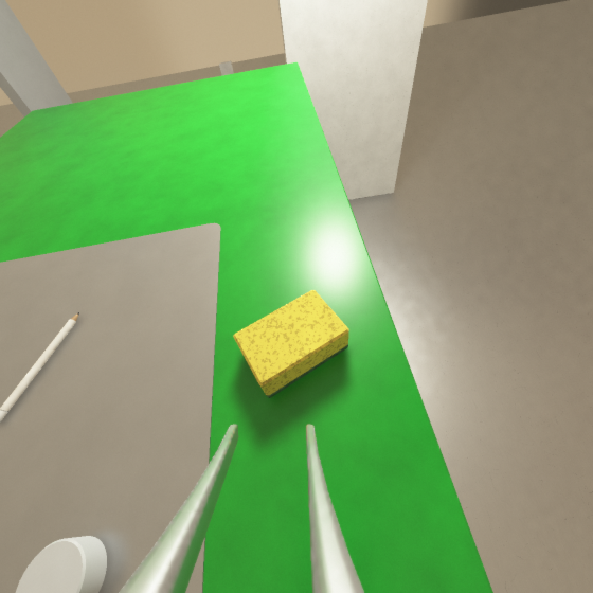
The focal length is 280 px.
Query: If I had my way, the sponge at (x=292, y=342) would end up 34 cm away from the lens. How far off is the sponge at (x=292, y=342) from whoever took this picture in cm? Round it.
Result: 25
